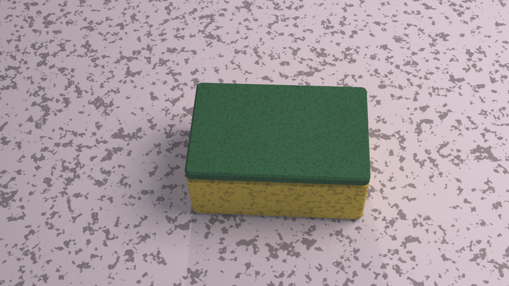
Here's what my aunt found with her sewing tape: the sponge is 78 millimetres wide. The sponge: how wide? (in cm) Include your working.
Actual size ≈ 7.8 cm, as given
So the width is 7.8 cm.
